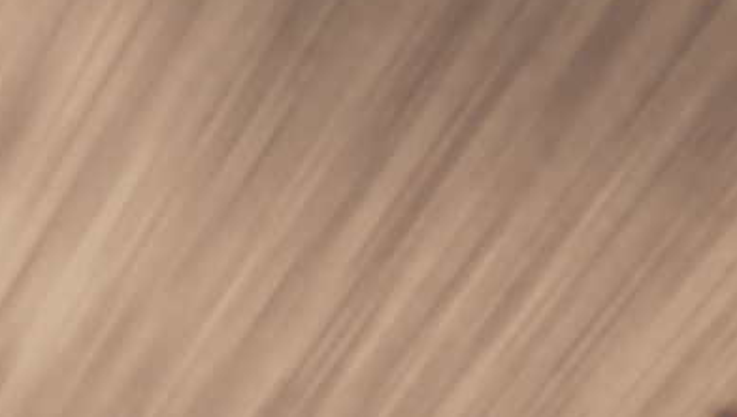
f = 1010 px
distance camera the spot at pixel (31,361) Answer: Roughly 4.4 inches.
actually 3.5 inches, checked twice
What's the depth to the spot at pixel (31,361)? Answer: 3.5 inches.
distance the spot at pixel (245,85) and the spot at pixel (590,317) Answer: Roughly 1.3 inches.
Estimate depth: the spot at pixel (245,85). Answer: Roughly 3.1 inches.
